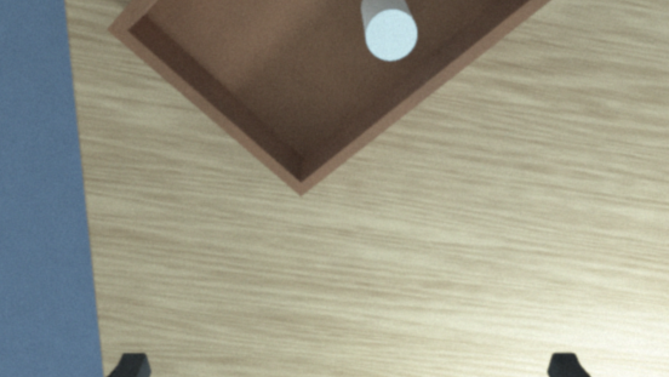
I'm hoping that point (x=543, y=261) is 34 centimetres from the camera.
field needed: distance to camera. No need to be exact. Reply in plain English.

Approximately 41 centimetres.

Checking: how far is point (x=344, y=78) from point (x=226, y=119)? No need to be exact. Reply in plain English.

It's about 8 centimetres.

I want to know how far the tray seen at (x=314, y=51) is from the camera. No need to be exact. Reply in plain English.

Close to 32 centimetres.

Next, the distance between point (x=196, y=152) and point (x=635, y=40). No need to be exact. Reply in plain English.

Somewhere around 29 centimetres.

